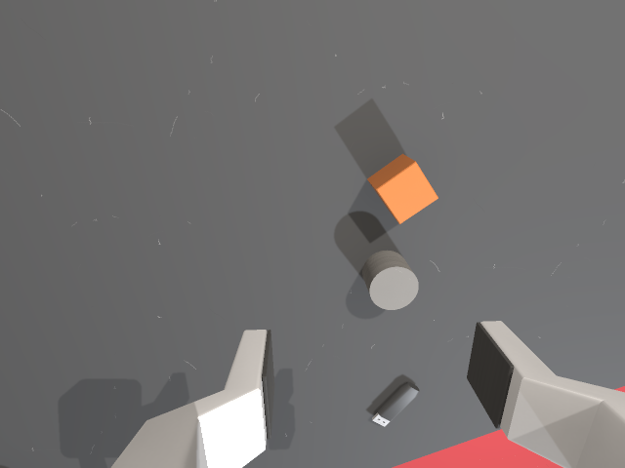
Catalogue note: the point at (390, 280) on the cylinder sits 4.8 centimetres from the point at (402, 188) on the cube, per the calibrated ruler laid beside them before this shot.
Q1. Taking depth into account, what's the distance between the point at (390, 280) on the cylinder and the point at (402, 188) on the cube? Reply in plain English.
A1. I get 4.8 centimetres.

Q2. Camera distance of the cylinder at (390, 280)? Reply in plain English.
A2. It's 18.7 centimetres away.

